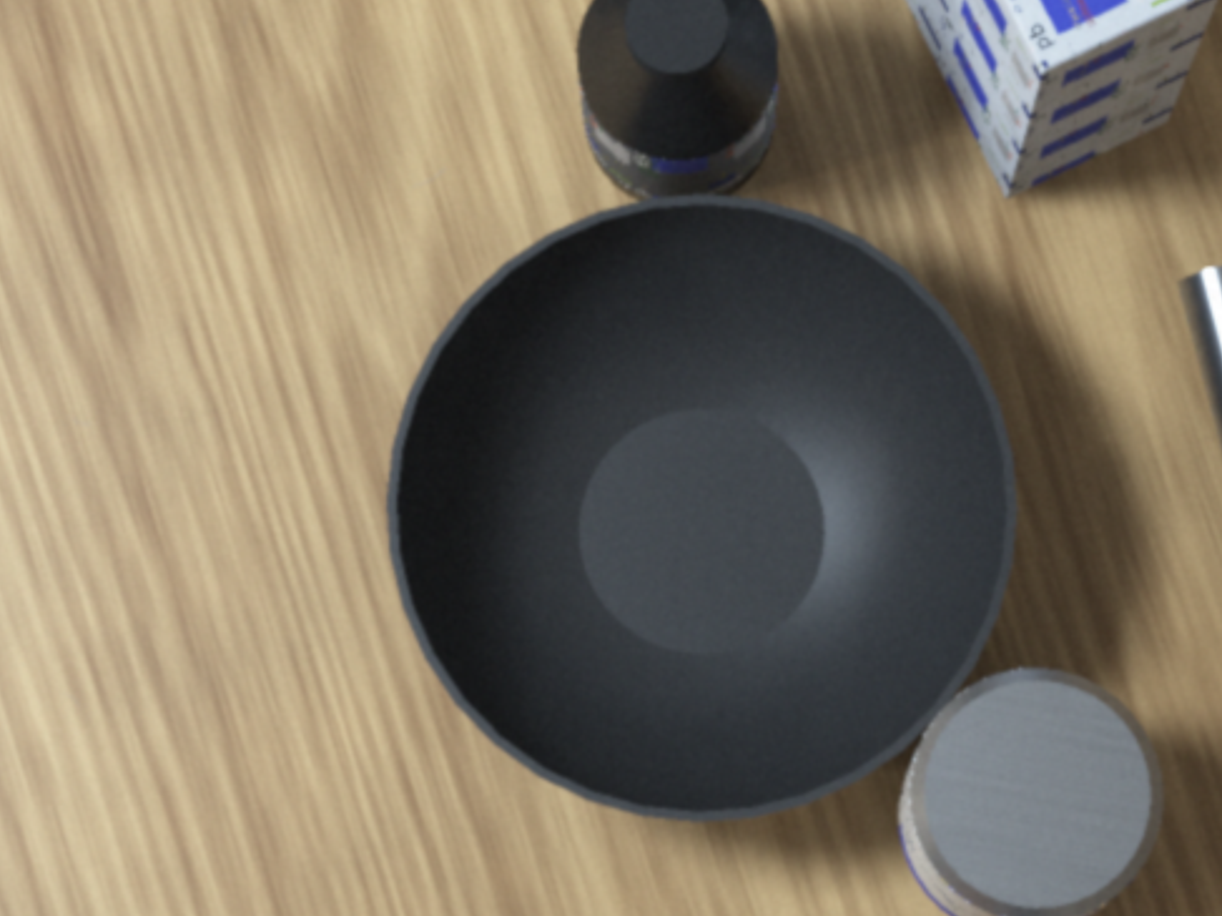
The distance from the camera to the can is 5.6 ft.
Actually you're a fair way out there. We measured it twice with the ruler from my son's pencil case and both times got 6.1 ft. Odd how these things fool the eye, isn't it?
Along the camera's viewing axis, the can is 6.1 ft out.
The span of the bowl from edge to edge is 0.7 ft.
